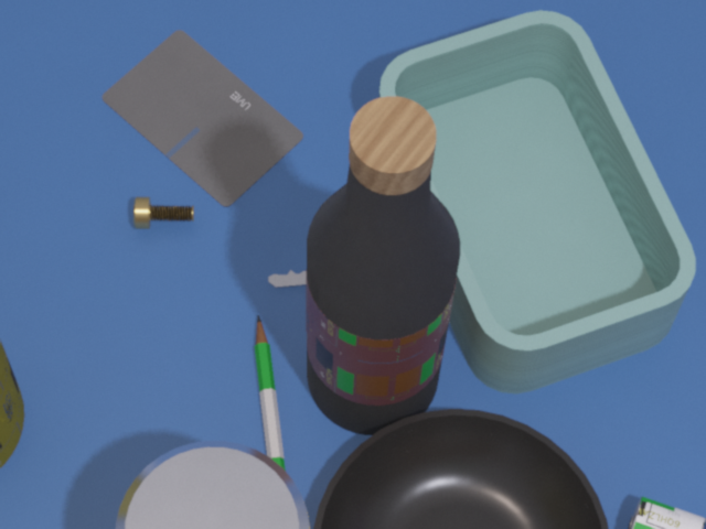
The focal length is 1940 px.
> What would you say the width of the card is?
about 54 mm
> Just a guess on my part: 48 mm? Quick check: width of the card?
about 54 mm
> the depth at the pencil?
about 866 mm
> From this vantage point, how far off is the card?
about 929 mm
